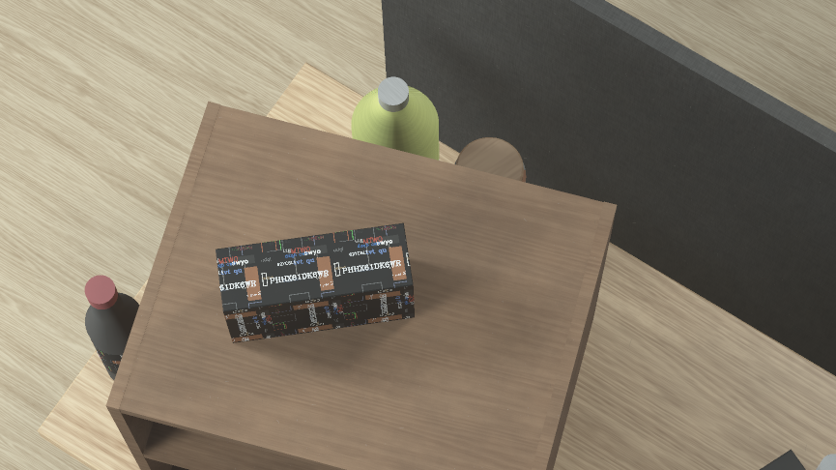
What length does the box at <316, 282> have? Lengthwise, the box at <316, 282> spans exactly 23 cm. 23 cm.
